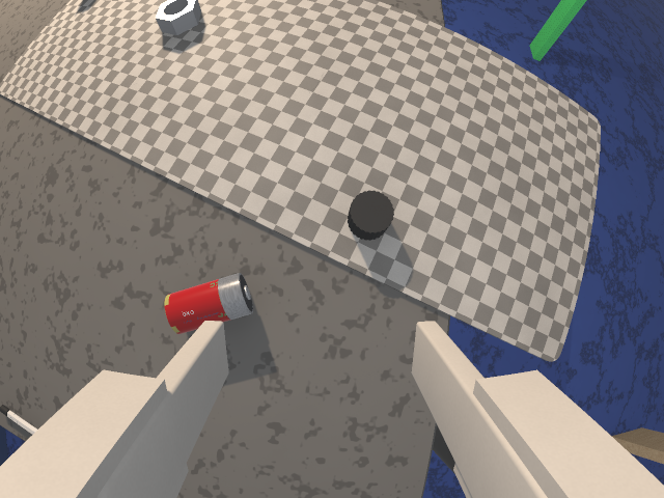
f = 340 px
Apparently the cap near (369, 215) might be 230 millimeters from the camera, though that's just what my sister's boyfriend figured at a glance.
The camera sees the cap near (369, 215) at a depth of 202 millimeters.
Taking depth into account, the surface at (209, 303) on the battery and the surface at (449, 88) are 244 millimeters apart.
